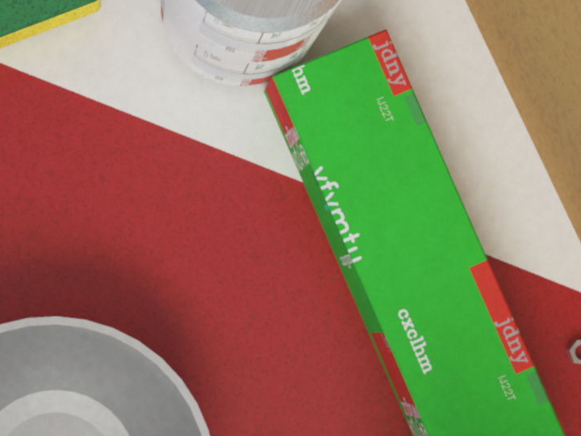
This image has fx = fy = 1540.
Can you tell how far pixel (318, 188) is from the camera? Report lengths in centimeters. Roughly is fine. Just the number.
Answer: 60
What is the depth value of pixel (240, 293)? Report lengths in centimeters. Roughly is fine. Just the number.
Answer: 63
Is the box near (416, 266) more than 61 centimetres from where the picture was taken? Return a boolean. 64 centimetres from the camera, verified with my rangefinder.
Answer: true
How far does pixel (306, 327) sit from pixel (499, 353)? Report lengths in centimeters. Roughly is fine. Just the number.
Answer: 9
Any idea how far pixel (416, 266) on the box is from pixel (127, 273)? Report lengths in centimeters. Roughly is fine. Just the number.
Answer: 13
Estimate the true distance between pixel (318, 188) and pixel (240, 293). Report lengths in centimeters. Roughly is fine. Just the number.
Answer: 6
